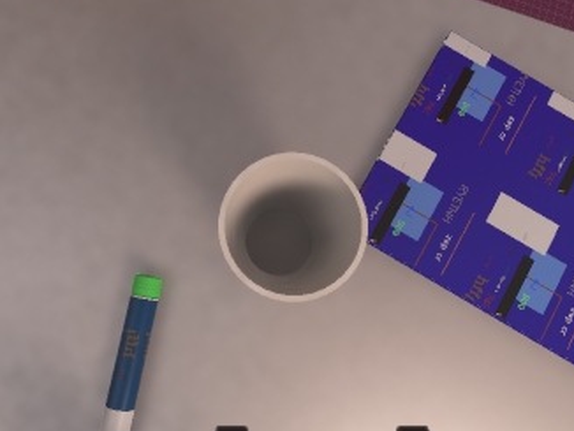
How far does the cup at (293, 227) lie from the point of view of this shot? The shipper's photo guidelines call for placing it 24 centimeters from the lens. 37.2 centimeters
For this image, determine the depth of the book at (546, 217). 38.3 centimeters
